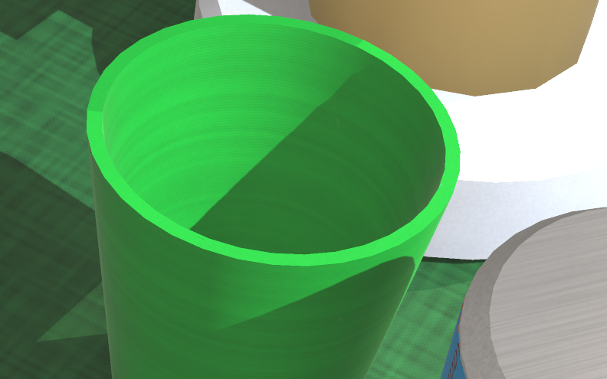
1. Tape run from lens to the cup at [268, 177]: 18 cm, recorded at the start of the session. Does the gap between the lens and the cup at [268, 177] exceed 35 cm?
no
